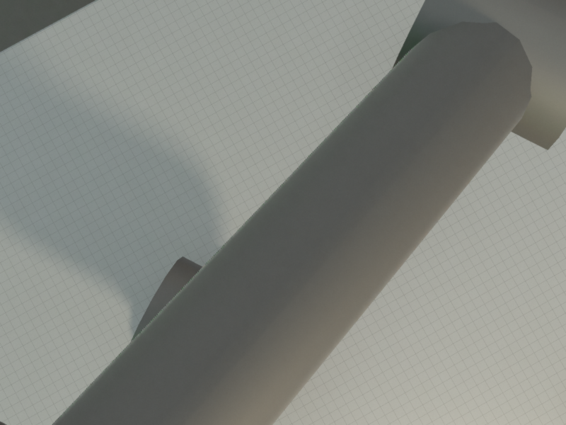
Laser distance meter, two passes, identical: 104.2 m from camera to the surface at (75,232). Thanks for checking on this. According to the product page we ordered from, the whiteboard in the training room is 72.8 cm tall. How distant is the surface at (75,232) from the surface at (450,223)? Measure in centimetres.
Roughly 32.5 cm.

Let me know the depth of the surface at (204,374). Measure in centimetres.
Roughly 50.4 cm.

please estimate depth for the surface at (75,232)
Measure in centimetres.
That 104.2 m doesn't fit this picture. I'd estimate 104.2 cm.

